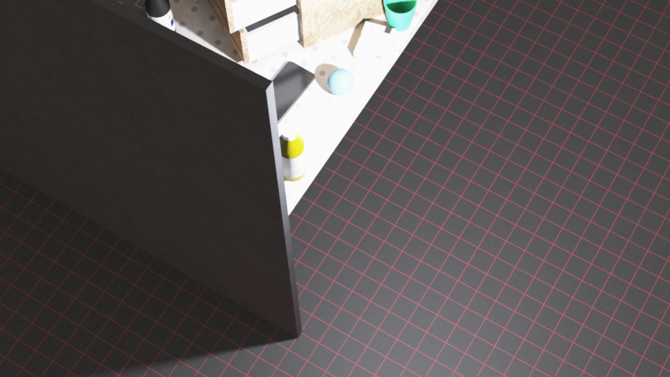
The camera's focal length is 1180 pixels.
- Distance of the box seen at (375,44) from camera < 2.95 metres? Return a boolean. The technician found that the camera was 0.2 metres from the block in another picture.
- true
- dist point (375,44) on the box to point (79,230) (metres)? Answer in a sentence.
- Between point (375,44) on the box and point (79,230), the distance is 1.01 metres.
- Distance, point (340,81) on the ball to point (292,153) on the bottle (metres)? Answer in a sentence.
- The Euclidean distance from point (340,81) on the ball to point (292,153) on the bottle measures 0.23 metres.
